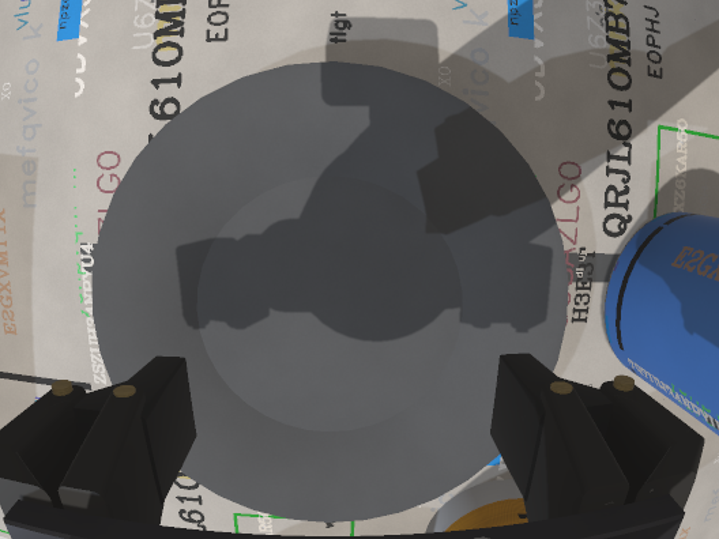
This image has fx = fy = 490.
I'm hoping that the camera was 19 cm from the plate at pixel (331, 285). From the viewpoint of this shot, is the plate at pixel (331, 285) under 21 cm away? yep
